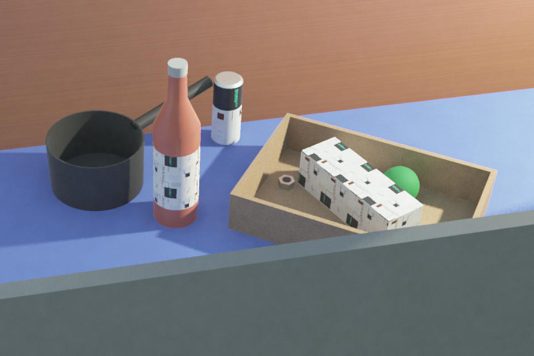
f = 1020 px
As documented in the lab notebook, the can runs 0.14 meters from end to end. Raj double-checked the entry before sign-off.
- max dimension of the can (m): 0.14
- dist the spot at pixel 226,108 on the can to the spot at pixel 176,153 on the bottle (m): 0.26
